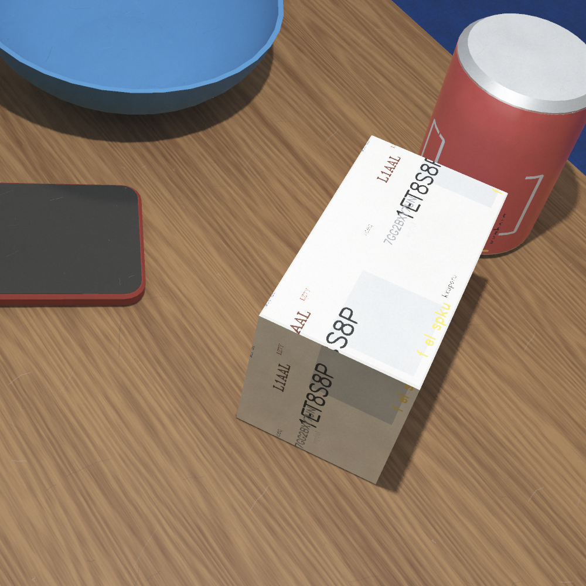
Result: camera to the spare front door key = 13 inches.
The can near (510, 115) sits 18.7 inches from the camera.
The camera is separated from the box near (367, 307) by 16.3 inches.
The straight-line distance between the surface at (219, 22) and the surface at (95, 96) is 5.3 inches.
